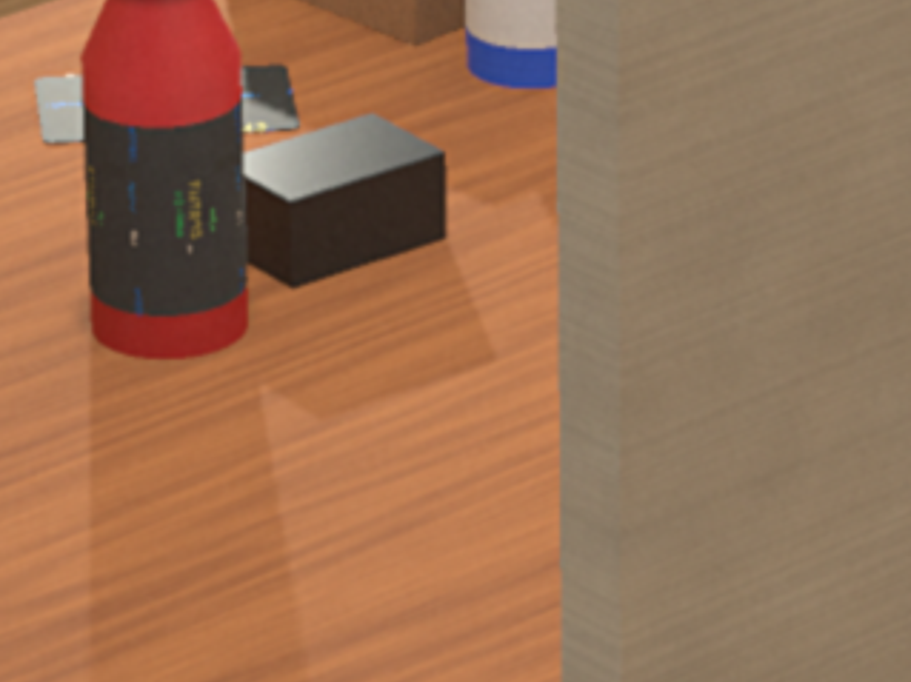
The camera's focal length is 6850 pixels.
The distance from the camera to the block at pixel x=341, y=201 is 7.1 feet.
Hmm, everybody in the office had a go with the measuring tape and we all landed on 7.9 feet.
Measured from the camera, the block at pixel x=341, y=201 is 7.9 feet away.
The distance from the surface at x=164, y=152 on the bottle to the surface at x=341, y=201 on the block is 0.3 feet.
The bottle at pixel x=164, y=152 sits 7.6 feet from the camera.
